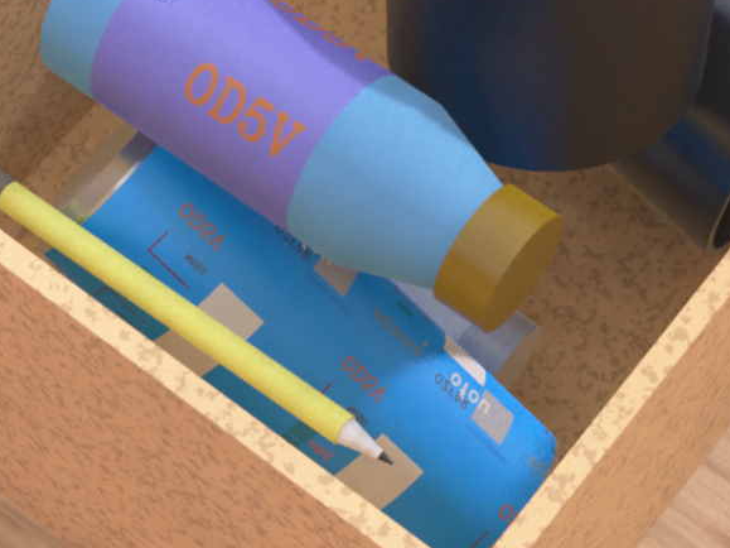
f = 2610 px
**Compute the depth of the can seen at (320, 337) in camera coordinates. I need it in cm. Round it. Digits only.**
61

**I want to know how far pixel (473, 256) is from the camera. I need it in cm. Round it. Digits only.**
55

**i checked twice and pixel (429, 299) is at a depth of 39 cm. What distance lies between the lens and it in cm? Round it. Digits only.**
39

